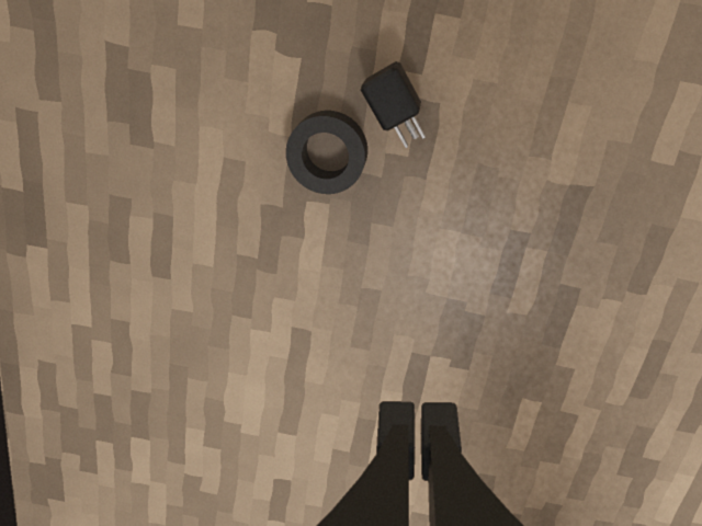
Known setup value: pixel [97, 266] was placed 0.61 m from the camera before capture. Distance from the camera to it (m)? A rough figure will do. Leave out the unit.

0.61

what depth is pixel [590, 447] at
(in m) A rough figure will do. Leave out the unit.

0.63

